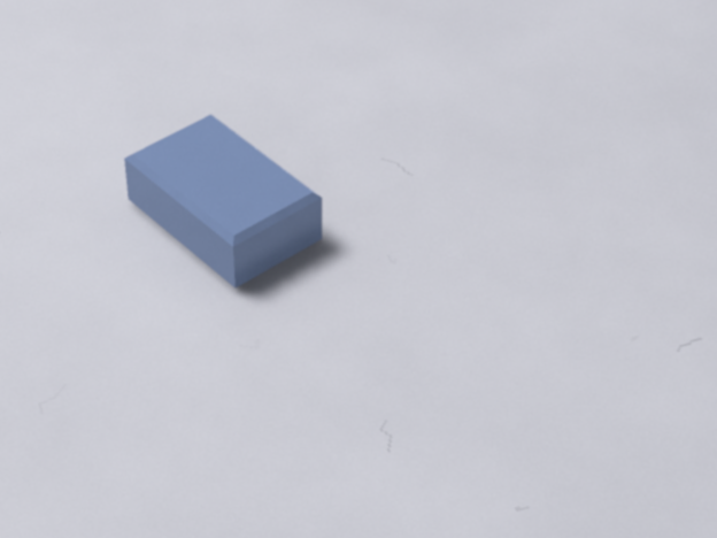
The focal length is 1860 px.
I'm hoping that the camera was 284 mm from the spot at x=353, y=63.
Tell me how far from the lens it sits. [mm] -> 483
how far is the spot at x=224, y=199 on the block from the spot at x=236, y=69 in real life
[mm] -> 72
